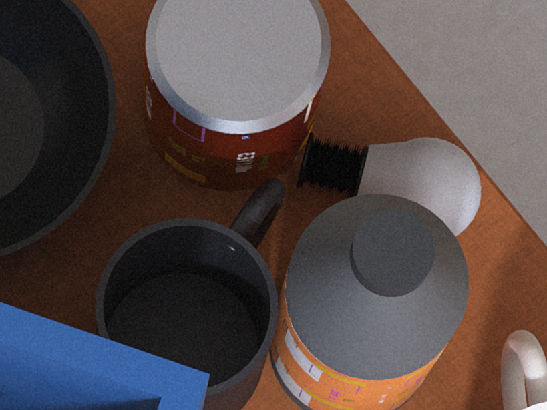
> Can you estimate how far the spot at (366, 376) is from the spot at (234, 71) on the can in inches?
5.3 inches
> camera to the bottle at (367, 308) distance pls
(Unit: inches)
41.3 inches
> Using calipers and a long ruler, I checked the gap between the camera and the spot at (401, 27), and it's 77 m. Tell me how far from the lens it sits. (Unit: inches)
Roughly 76.6 inches. The 77 m figure must have the wrong number or unit.
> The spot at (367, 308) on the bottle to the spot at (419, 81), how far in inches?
35.4 inches
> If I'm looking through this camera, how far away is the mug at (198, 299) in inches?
47.8 inches
